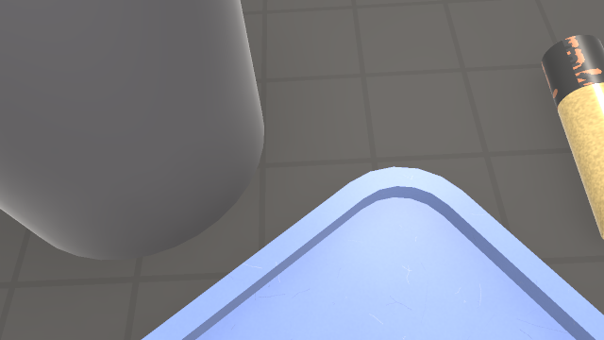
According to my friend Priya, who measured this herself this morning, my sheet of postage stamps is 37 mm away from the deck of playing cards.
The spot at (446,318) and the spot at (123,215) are 88 mm apart.
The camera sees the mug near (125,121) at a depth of 91 mm.
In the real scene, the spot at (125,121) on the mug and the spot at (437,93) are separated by 112 mm, point to point.
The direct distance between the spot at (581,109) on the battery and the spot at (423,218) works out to 59 mm.
